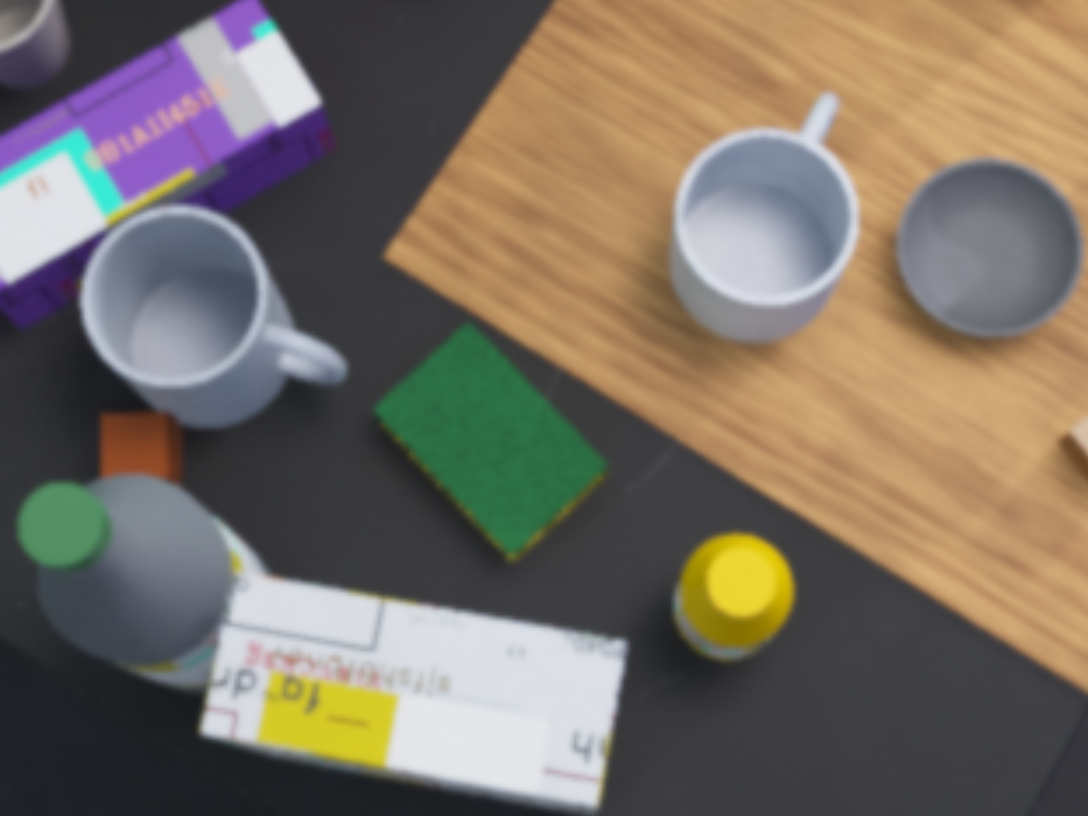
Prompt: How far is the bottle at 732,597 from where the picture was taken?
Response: ~94.6 cm

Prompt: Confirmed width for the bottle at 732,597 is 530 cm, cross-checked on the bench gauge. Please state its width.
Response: It looks closer to 5.1 cm, so I'd double-check that 530 cm.

